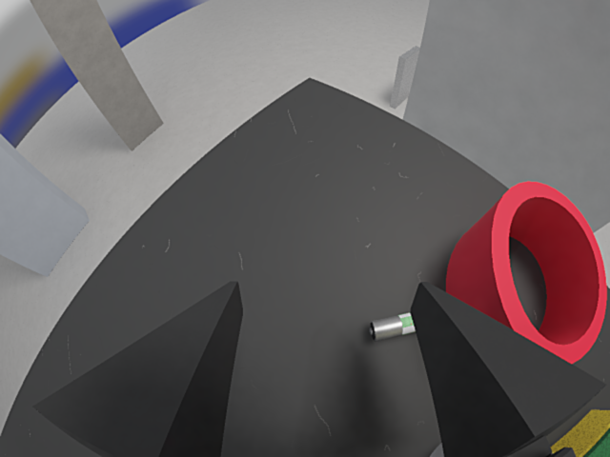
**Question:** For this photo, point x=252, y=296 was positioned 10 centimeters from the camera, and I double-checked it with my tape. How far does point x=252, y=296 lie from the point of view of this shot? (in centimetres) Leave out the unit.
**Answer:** 10

